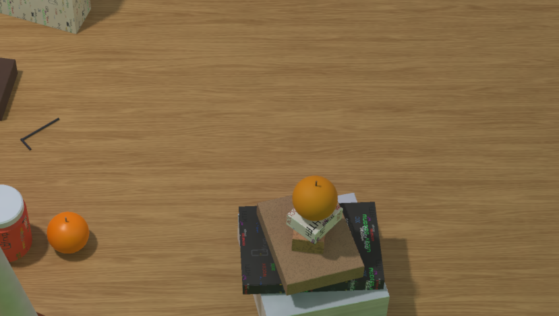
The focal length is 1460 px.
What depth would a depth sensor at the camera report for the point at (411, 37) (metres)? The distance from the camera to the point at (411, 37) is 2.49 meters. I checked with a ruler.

2.49 meters

